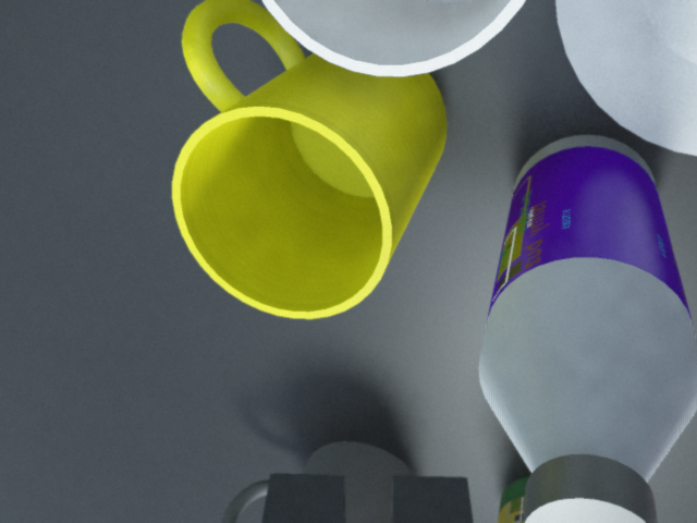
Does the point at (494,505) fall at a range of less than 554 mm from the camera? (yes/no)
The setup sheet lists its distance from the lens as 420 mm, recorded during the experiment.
Yes.

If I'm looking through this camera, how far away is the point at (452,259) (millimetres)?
336 mm.

